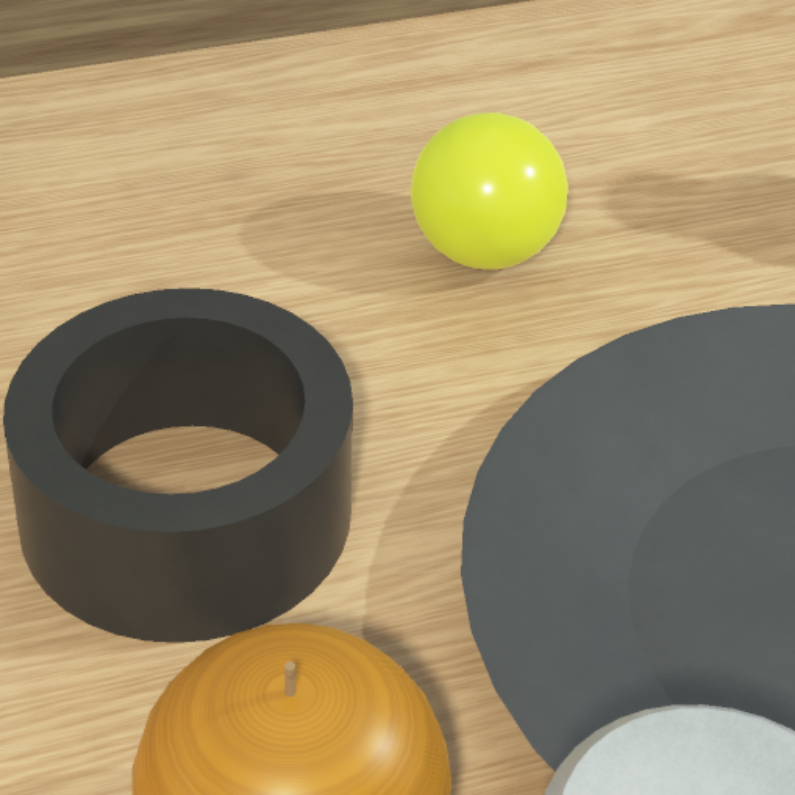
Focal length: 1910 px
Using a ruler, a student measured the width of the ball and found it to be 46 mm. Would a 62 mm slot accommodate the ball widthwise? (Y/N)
Y
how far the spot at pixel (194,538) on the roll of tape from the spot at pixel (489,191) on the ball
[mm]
153 mm
